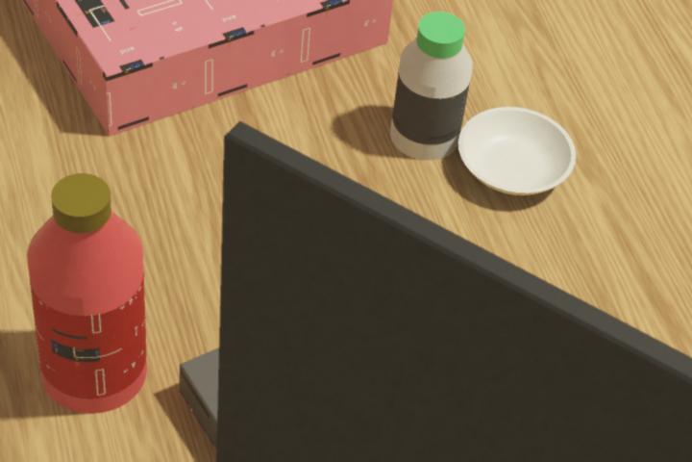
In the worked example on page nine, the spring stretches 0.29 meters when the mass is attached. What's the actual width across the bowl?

~0.08 meters

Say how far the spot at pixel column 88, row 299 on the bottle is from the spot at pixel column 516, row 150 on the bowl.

~0.36 meters

